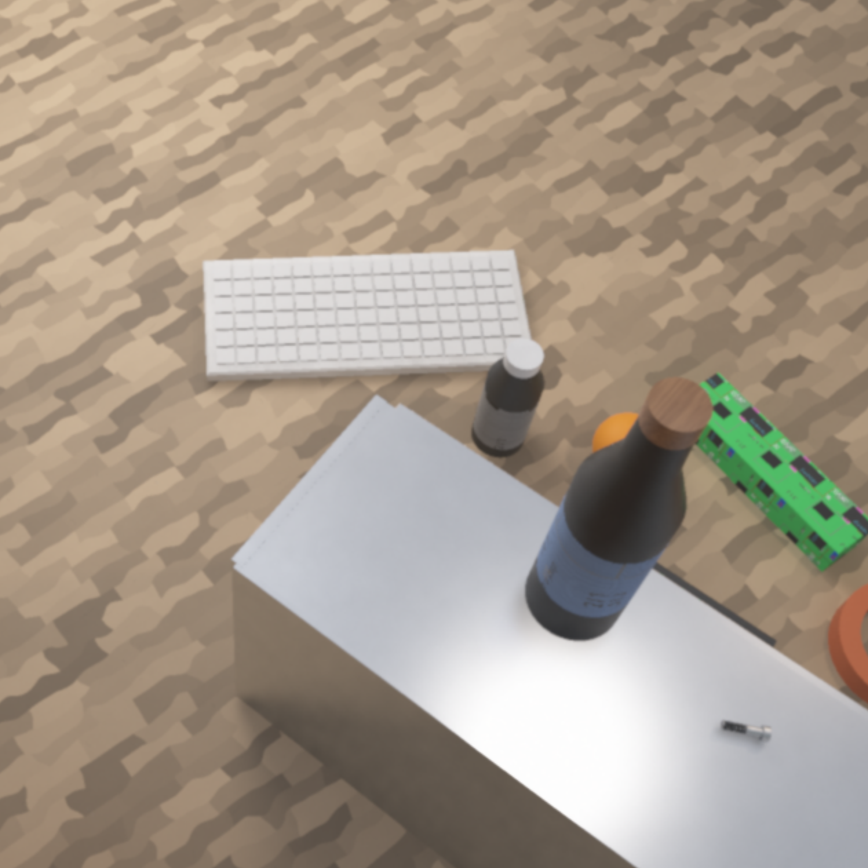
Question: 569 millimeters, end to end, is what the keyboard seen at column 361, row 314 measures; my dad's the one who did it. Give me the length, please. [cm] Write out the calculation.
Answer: True size ≈ 56.9 cm (from the question)
Answer: 56.9 cm
